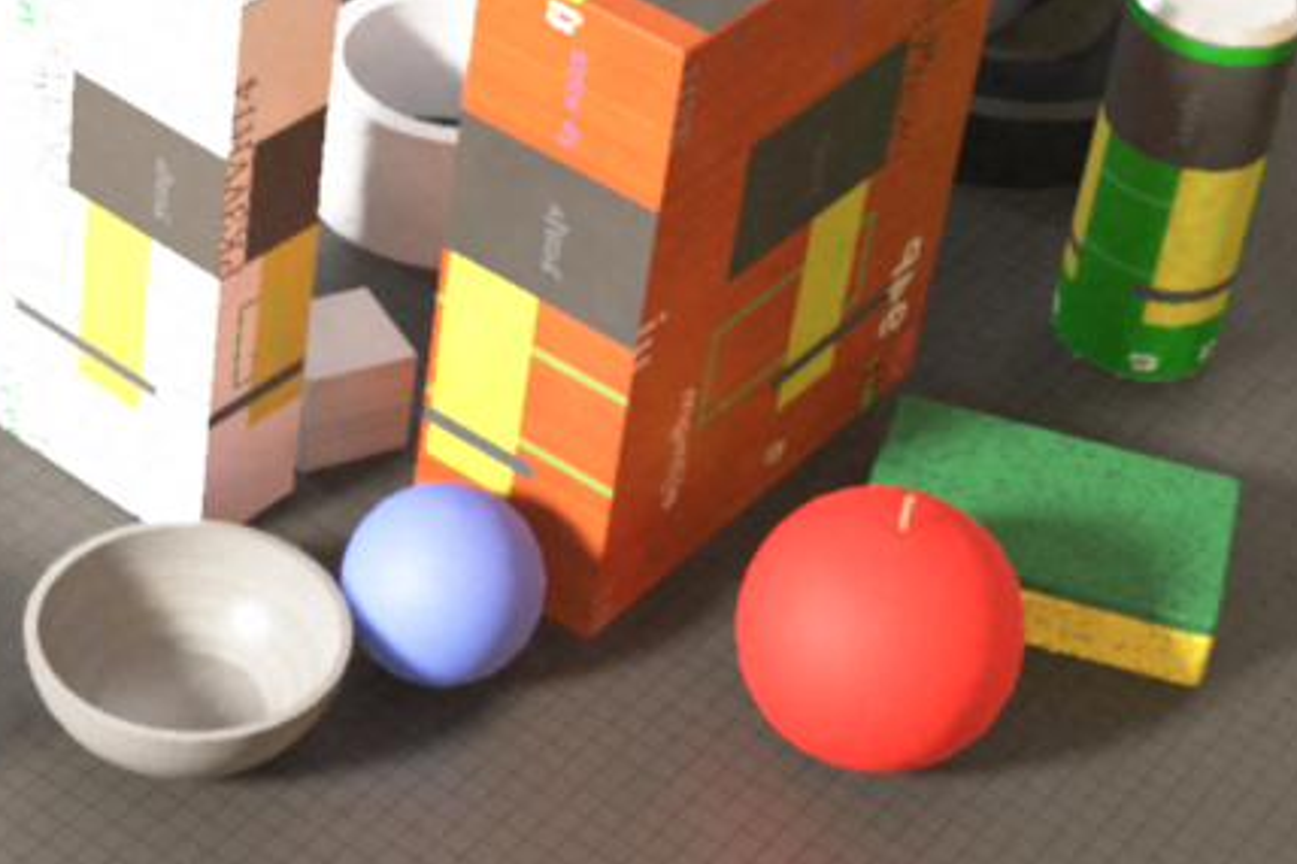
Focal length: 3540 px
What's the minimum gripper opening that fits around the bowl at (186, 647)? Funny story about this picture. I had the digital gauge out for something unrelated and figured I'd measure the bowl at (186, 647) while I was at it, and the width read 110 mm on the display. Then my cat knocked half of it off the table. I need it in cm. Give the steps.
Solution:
Actual size = 11.0 cm (as stated)
There's nothing to calculate: the width is 11.0 cm.
